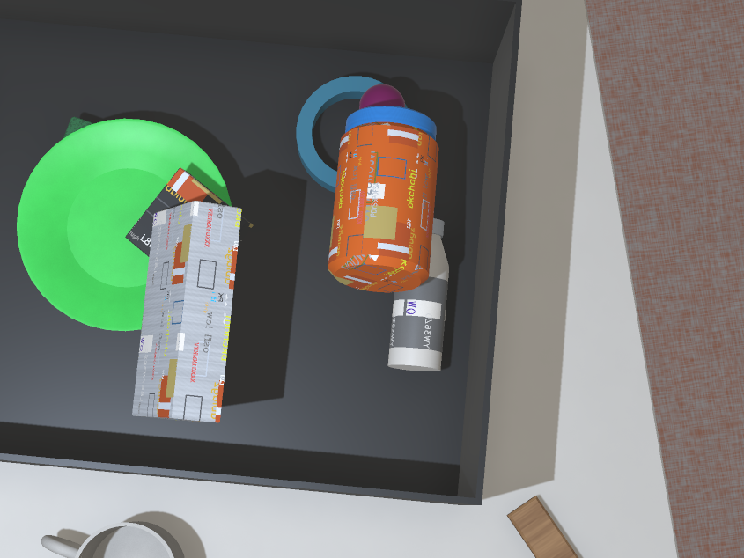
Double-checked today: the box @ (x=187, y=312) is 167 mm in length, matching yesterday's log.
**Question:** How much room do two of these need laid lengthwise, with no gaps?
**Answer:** 334 mm

